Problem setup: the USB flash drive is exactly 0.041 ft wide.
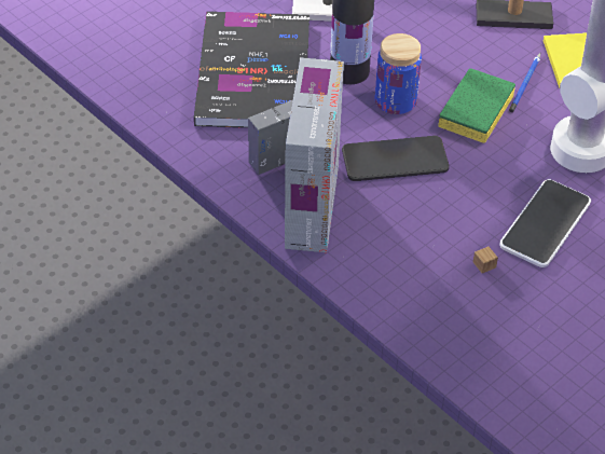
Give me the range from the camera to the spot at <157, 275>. 9.2 ft
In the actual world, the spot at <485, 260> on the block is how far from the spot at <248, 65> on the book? 1.6 ft
